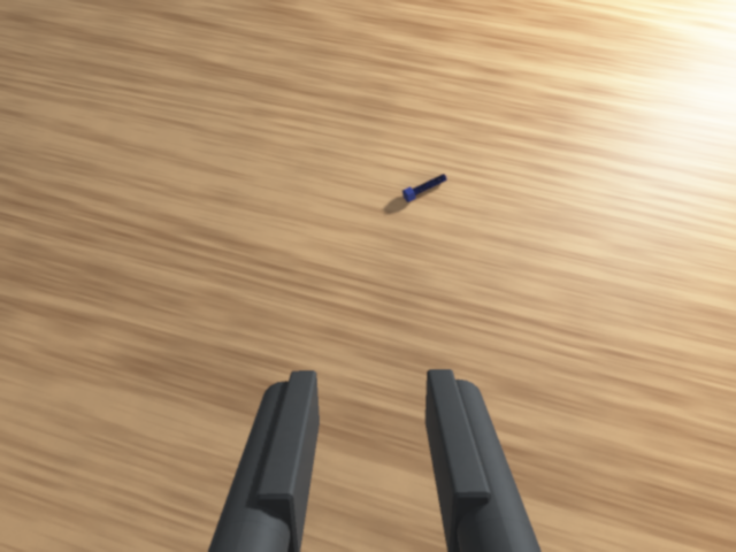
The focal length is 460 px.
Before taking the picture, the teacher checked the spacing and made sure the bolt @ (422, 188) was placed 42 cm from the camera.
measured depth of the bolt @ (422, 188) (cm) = 42
